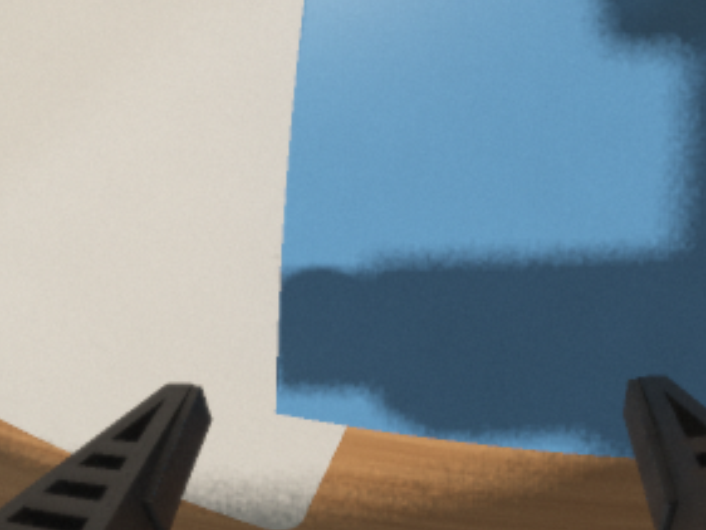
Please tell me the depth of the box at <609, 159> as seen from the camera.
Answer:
0.143 m
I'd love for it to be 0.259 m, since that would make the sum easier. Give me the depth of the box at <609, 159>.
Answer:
0.143 m
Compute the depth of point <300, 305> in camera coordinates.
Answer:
0.174 m
